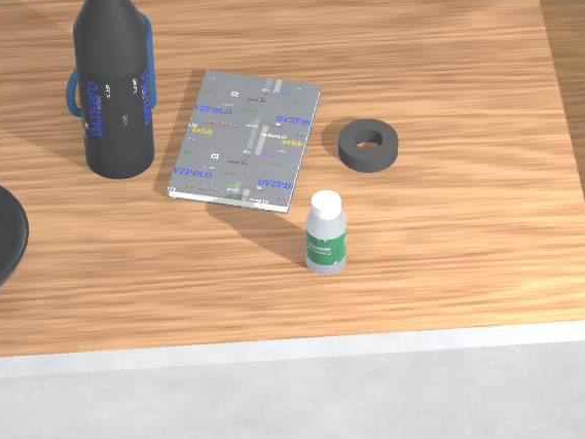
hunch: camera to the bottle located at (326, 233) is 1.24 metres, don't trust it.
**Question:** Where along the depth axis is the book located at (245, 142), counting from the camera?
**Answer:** around 2.61 metres

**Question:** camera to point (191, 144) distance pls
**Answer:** around 2.61 metres

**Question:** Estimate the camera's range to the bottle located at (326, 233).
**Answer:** around 2.44 metres

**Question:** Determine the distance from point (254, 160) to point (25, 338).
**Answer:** around 0.34 metres

